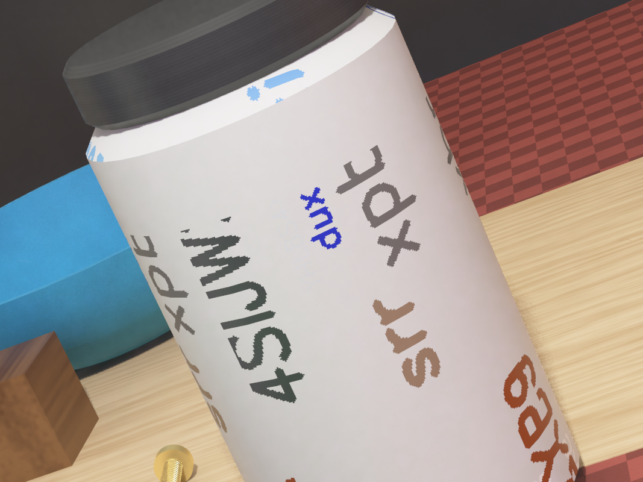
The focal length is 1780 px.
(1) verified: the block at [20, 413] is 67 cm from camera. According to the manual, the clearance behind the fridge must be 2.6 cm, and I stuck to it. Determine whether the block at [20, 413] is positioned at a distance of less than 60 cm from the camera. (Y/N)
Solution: N
